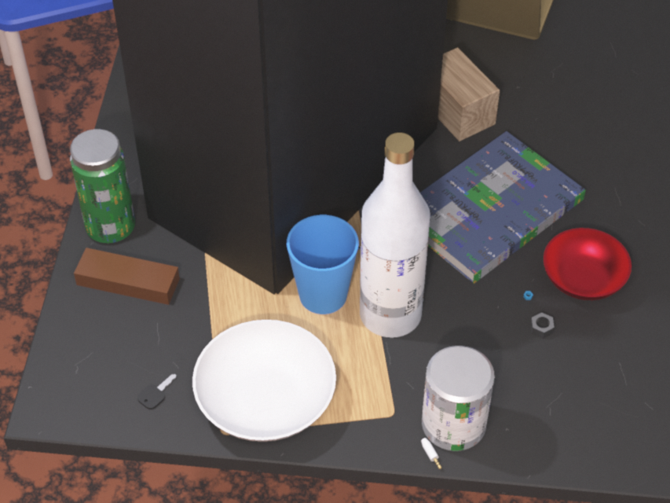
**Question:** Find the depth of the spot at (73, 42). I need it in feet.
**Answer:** 10.9 feet

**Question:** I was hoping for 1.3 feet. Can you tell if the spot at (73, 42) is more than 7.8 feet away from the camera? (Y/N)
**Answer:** Y

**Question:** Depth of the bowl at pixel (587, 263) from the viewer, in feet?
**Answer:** 5.7 feet

